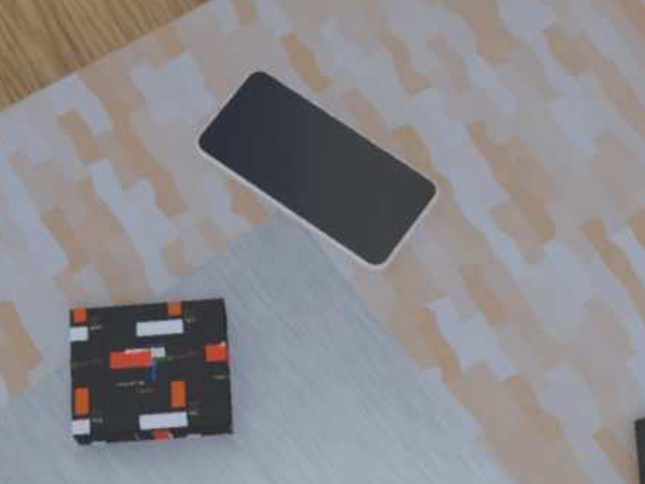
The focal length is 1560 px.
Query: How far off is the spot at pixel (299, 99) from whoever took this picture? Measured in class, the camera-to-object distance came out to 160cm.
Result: 160cm
